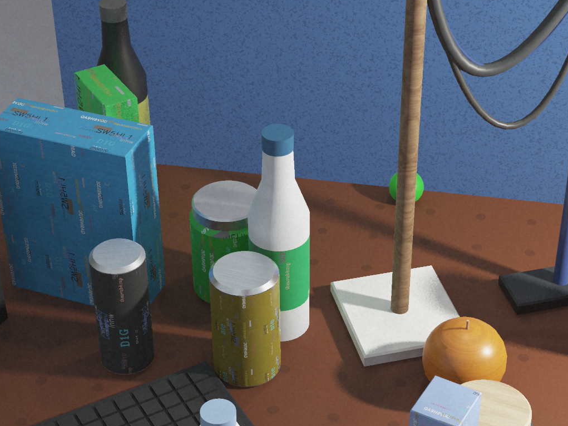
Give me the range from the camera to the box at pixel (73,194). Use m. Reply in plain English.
The distance between the lens and the box at pixel (73,194) is 1.3 m.

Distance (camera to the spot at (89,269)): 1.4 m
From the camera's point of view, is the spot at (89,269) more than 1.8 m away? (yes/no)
no

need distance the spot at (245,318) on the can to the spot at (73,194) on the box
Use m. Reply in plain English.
Measured in 3D, the distance from the spot at (245,318) on the can to the spot at (73,194) on the box is 0.2 m.

